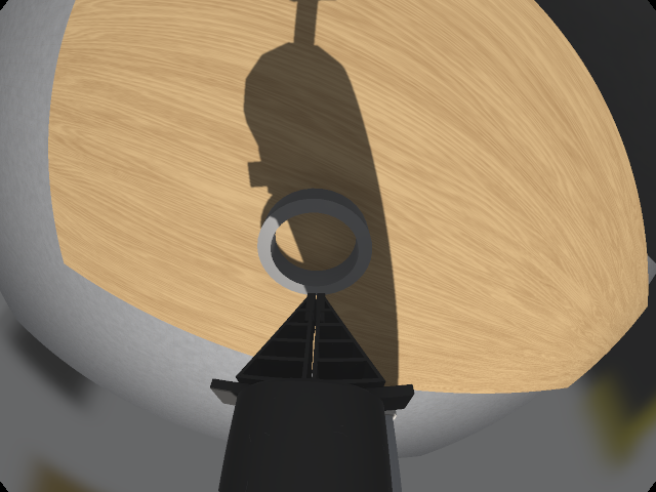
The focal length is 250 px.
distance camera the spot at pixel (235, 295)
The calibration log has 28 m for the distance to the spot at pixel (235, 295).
I think there's been a mix-up: it looks like 27.6 centimetres, not 28 m.
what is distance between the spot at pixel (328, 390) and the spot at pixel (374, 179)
16.9 centimetres.
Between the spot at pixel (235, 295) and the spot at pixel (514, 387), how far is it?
75.9 centimetres.
